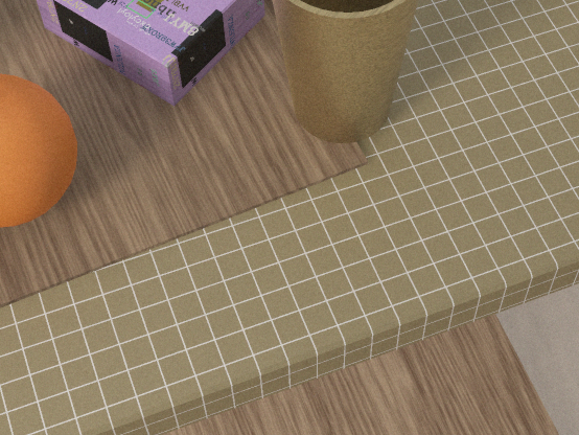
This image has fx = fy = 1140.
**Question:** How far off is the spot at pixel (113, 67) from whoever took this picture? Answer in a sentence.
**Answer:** The range from the camera to the spot at pixel (113, 67) is 55.3 centimetres.

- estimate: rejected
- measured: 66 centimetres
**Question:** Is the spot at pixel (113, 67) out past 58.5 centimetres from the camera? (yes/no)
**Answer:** yes

